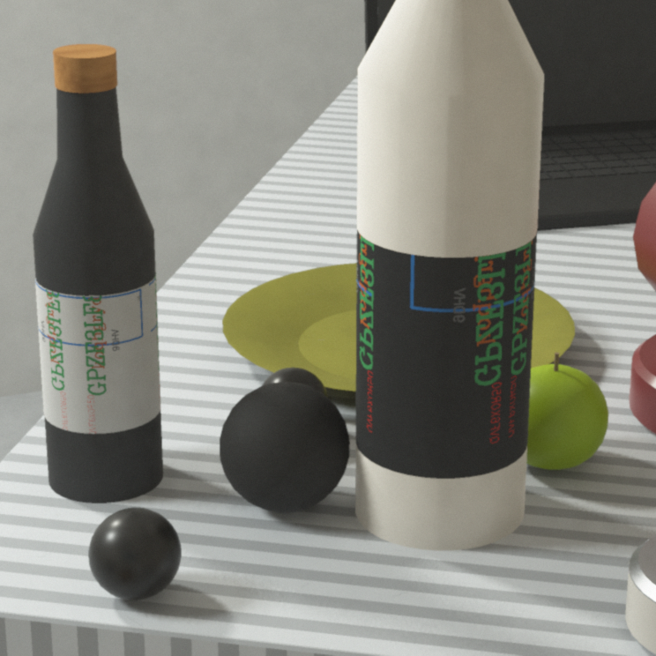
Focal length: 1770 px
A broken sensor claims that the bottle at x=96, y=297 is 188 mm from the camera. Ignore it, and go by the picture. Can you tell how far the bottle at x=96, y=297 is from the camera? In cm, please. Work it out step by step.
True span ≈ 23.5 cm
Opposite edges: (82, 44), (109, 502)
Span in pixels = √((109 − 82)² + (502 − 44)²) = 459 px
Distance from the camera = focal length × true span / span in pixels = 1770 × 23.5 / 459 = 90.6 cm
